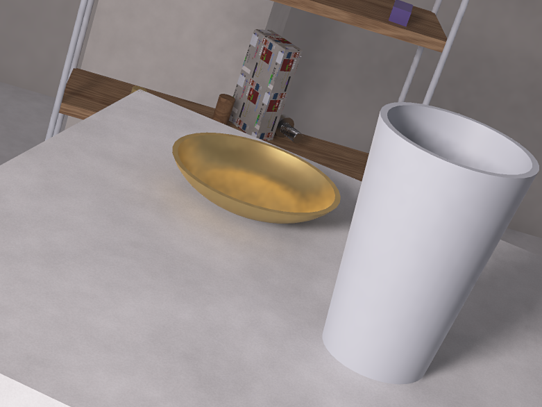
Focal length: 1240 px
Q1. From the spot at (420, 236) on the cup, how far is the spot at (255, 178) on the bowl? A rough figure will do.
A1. 20 cm

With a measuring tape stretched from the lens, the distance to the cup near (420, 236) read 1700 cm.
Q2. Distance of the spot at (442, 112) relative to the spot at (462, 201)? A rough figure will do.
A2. 7 cm

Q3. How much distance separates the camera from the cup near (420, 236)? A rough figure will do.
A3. About 49 cm, going by the photo. Is 1700 cm a typo?

